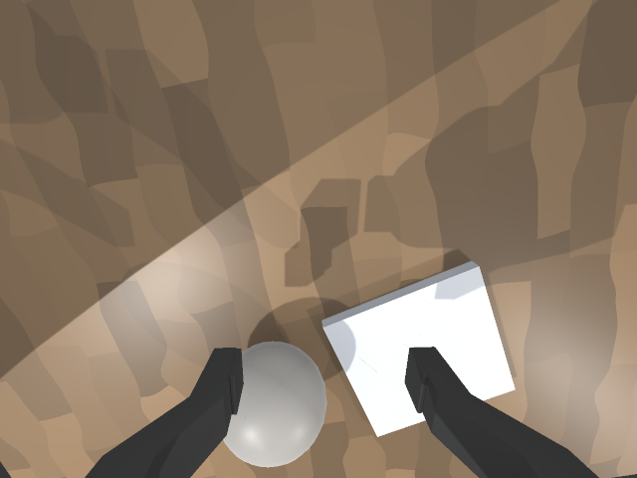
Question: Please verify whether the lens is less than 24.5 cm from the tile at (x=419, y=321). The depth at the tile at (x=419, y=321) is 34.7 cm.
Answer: no

